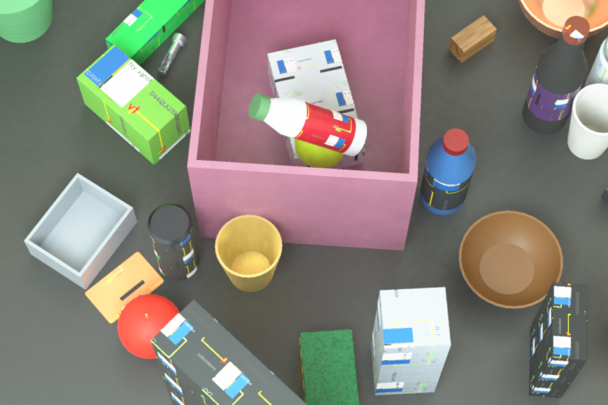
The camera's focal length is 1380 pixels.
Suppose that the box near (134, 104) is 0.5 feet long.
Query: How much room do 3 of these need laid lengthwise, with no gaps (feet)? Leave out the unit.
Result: 1.5
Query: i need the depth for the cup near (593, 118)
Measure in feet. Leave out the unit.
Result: 6.1
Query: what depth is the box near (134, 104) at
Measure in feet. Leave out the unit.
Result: 5.9
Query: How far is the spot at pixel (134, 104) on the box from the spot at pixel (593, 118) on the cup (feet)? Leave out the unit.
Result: 2
